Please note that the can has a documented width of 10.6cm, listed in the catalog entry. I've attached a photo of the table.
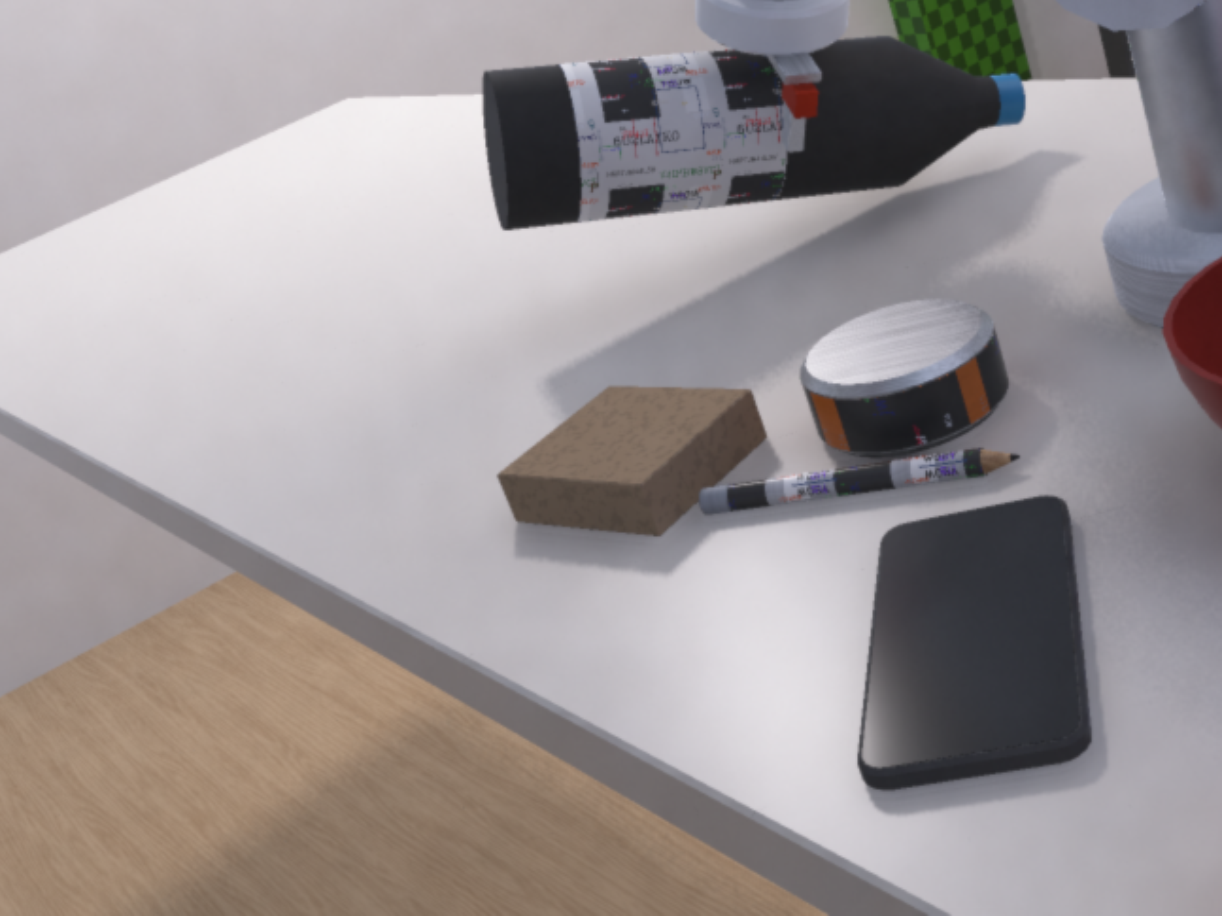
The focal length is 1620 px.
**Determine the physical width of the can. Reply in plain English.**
10.6cm

